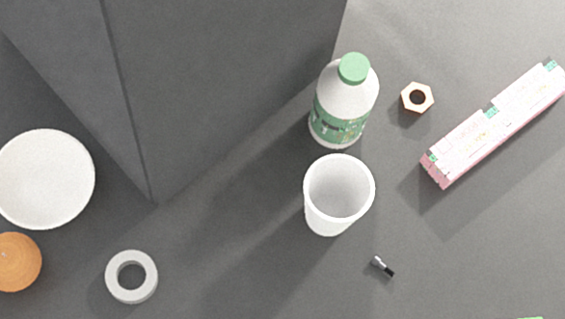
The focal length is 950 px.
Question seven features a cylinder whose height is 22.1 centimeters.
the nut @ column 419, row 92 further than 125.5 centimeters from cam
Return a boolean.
False
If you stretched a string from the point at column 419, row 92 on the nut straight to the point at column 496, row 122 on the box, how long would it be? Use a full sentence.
The Euclidean distance from the point at column 419, row 92 on the nut to the point at column 496, row 122 on the box measures 9.1 centimeters.
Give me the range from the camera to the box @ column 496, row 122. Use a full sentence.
The range from the camera to the box @ column 496, row 122 is 104.5 centimeters.
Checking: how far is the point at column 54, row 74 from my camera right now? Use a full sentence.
The scene depth at the point at column 54, row 74 is 97 centimeters.
